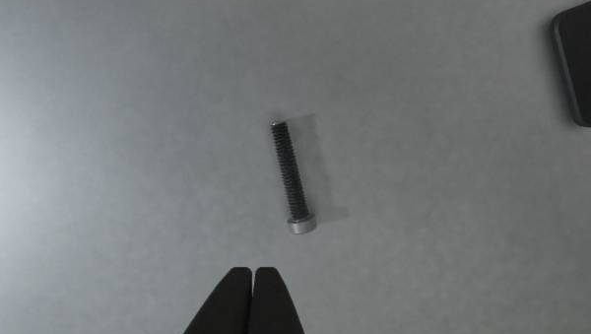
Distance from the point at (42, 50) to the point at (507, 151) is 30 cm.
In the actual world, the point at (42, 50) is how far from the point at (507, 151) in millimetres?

300 mm

